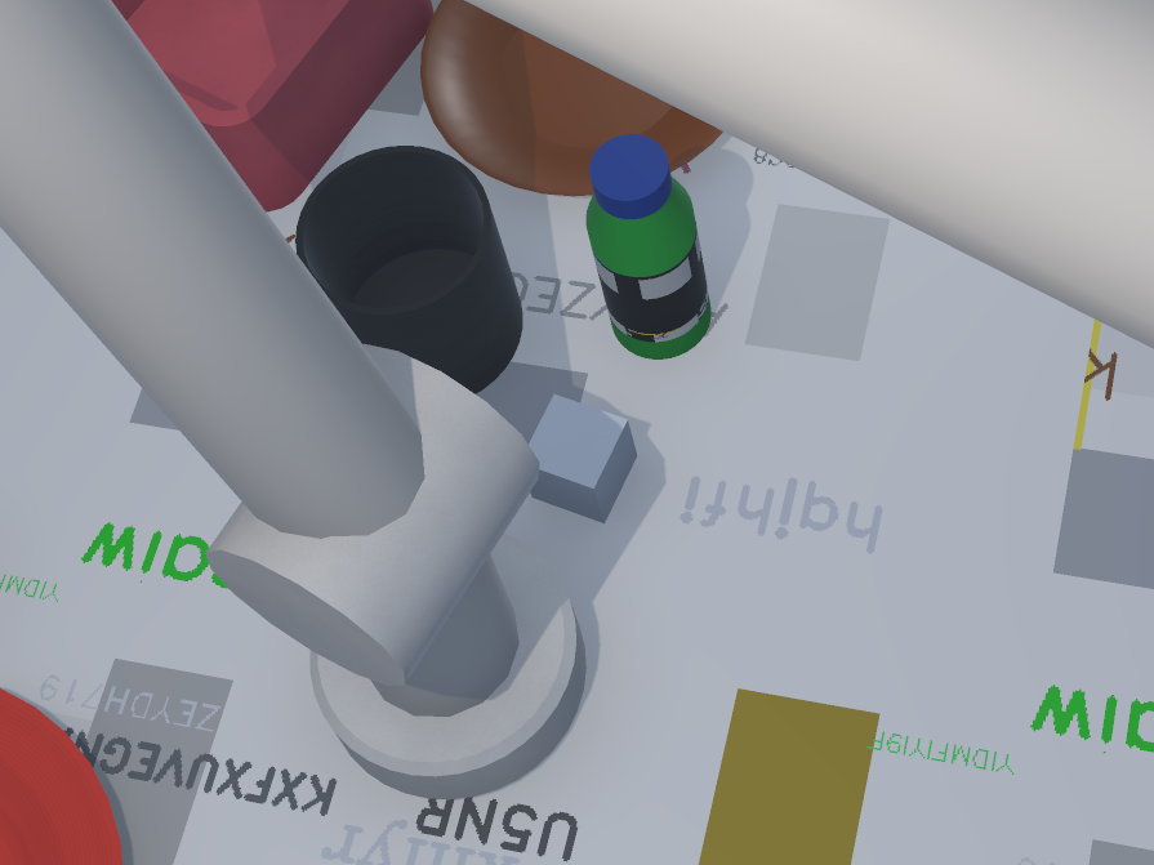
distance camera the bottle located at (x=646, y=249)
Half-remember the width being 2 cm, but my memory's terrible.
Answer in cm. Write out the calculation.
Actual size ≈ 4.1 cm
Edges: (594, 259), (697, 234)
Apparent size = √((697 − 594)² + (259 − 234)²) = 106 px
Focal length ≈ 2340 px
Distance from the camera = focal length × actual size / apparent size = 2340 × 4.1 / 106 = 90.5 cm
